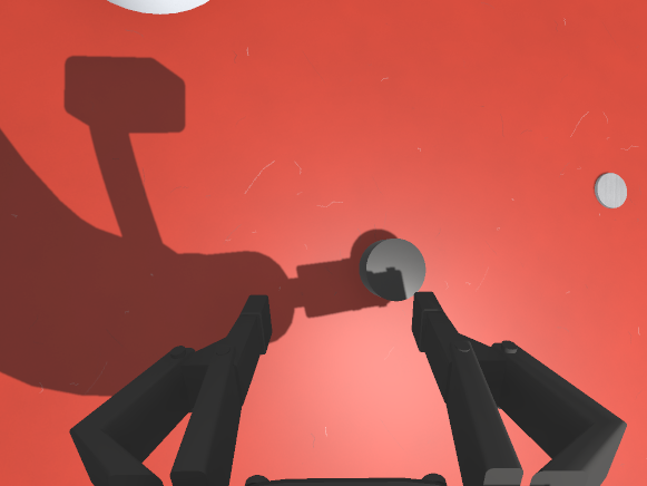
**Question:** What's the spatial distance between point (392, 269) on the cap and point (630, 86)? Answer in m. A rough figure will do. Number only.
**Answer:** 0.21

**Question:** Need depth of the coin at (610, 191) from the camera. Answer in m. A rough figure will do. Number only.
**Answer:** 0.19

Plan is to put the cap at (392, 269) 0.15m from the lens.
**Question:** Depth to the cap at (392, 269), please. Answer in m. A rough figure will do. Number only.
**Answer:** 0.16

